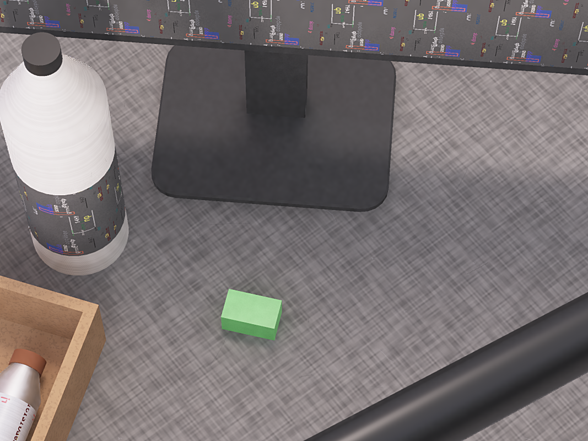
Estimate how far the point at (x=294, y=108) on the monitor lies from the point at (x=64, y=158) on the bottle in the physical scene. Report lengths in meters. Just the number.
0.3
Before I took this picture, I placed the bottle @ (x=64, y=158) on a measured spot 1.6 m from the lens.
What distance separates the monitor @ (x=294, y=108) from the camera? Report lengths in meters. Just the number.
1.9
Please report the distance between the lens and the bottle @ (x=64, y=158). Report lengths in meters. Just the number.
1.6
